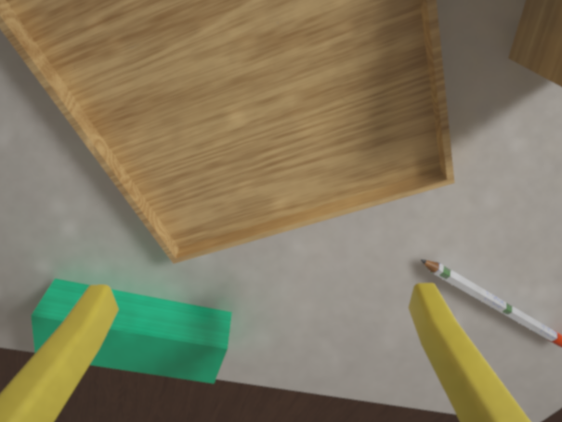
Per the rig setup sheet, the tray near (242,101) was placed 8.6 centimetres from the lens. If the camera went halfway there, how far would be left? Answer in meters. 0.043 m
